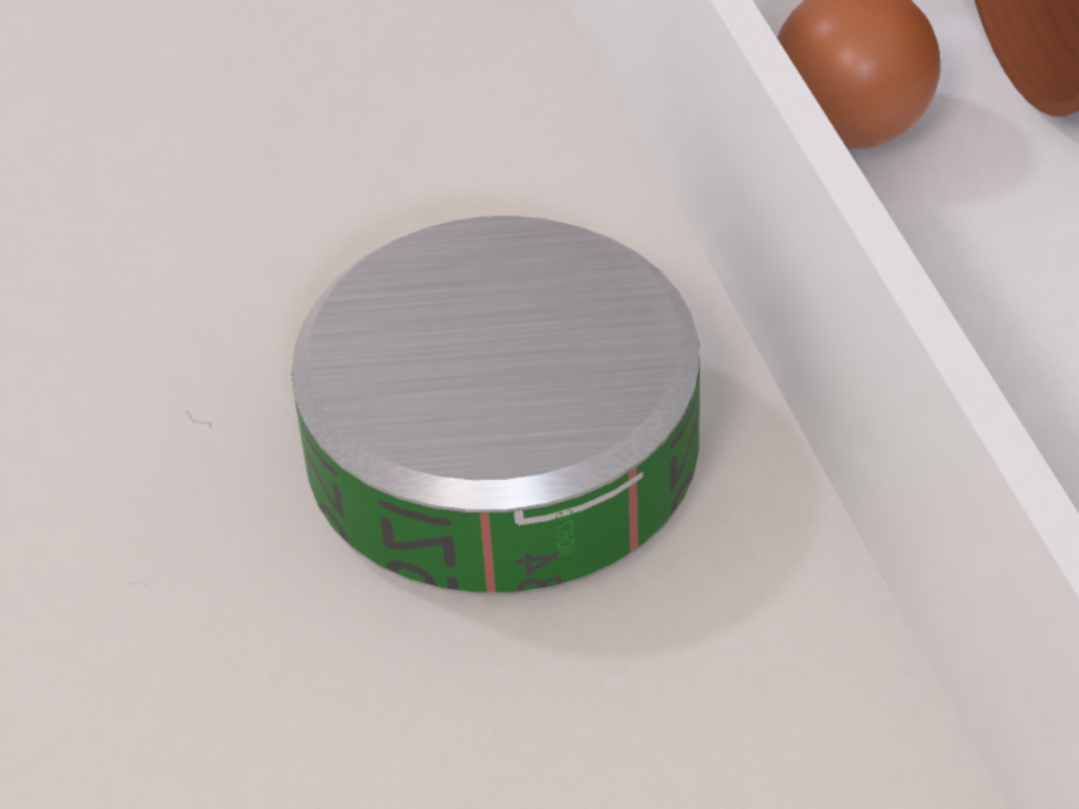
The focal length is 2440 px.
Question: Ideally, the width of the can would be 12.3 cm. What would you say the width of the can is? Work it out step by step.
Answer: Depth ≈ 50.0 cm
Edge pixels: (296, 405), (699, 405)
Apparent span = 699 - 296 = 403 px
Physical span = depth · apparent span / focal length = 50.0 · 403 / 2440 = 8.3 cm
